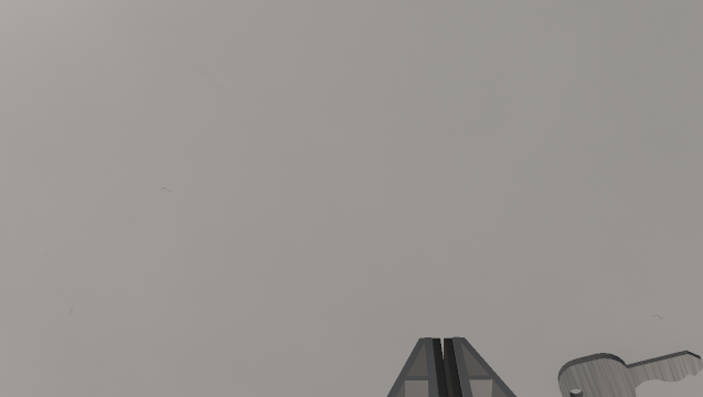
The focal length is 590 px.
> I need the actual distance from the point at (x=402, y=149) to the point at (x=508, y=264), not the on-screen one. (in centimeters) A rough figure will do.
5
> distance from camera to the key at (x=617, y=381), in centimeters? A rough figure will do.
17
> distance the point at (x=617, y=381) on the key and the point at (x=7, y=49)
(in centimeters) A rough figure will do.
20
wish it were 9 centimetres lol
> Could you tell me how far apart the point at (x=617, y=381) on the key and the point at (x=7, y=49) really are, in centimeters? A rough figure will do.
20
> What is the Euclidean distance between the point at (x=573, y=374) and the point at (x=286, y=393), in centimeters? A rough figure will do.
10
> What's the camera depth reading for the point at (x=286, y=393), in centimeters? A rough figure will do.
20
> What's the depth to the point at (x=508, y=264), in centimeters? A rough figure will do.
17
